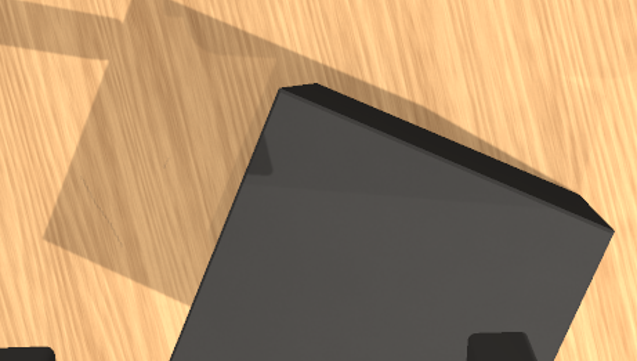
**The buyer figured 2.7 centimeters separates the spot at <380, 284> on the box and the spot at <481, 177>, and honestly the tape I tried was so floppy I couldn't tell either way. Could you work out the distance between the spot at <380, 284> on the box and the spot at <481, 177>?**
approx. 3.4 centimeters

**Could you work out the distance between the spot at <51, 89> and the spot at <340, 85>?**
approx. 9.2 centimeters

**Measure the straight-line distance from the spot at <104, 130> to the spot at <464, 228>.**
approx. 12.8 centimeters

